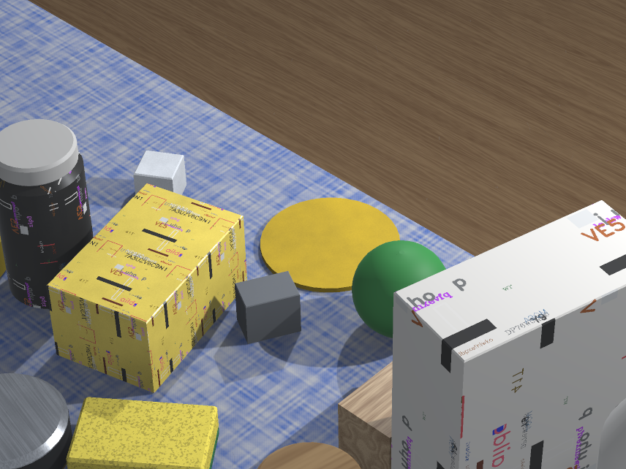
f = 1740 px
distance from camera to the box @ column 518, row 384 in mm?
932 millimeters.
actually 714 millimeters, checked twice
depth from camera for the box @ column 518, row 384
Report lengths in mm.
714 millimeters.
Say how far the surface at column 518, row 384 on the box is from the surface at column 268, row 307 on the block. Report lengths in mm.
215 millimeters.
